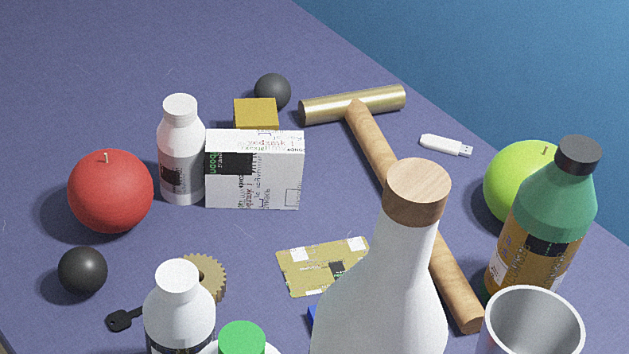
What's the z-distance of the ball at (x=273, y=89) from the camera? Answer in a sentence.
The distance between the lens and the ball at (x=273, y=89) is 0.848 metres.
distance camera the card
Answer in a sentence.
The range from the camera to the card is 0.741 metres.
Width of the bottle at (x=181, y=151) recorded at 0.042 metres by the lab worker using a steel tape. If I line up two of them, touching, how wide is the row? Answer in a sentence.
Going by the figure you gave, it's 0.084 metres.
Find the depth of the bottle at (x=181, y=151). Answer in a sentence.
The depth of the bottle at (x=181, y=151) is 0.732 metres.
